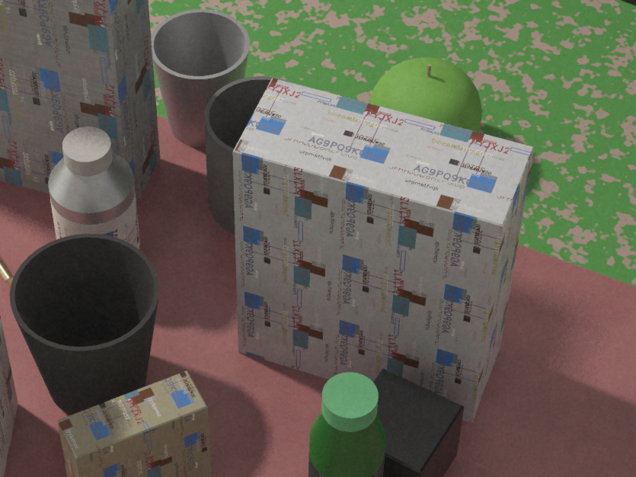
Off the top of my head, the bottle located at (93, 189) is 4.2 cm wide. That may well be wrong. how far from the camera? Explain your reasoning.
True size ≈ 5.4 cm
Edges: (49, 194), (134, 186)
Apparent size = √((134 − 49)² + (194 − 186)²) = 85 px
Focal length ≈ 1740 px
Depth = focal length × true size ÷ apparent size = 1740 × 5.4 ÷ 85 = 110.5 cm
